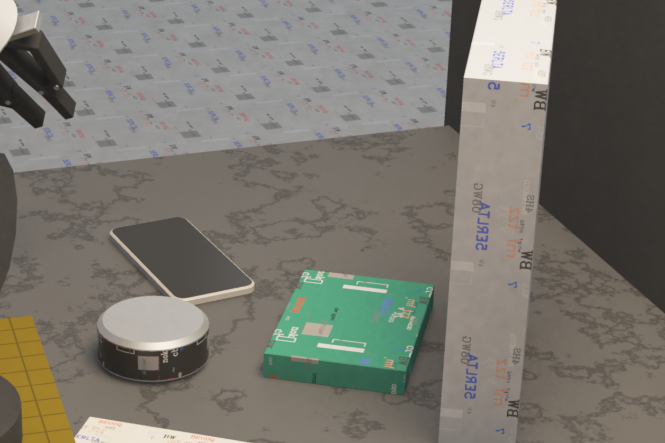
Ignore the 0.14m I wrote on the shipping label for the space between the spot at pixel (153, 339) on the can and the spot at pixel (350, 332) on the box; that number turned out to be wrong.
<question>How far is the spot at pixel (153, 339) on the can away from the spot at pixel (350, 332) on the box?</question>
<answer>0.16m</answer>
